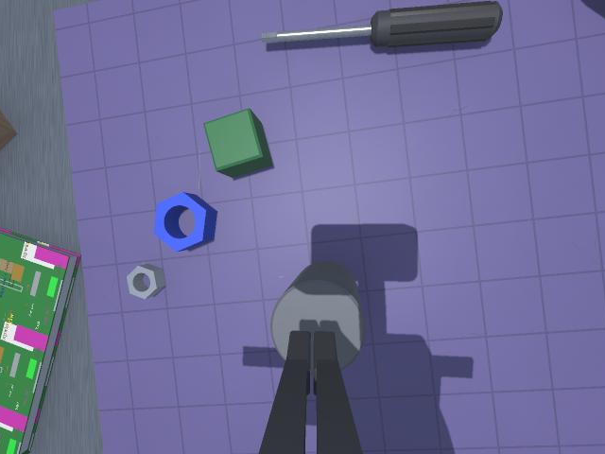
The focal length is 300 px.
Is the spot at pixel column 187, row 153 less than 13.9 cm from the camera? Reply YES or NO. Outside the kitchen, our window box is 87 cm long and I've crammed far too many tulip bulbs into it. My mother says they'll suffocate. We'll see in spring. NO
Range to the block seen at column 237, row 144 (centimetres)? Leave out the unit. 16.8
